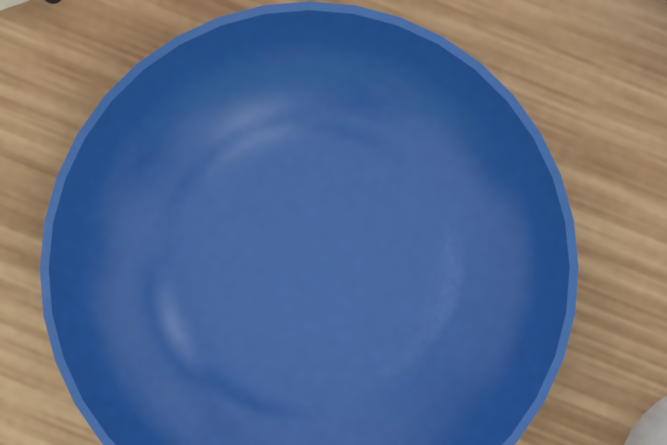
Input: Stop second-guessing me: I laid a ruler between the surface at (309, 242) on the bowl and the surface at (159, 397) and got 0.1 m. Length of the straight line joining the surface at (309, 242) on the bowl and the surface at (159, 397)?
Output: Using the given value, 0.1 m.
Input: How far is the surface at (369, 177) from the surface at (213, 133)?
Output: It comes to 0.076 m.
